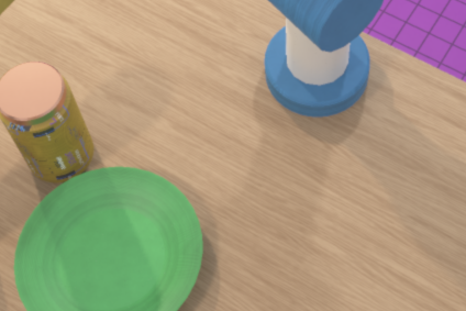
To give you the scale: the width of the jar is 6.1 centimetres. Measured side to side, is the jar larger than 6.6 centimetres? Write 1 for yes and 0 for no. 0
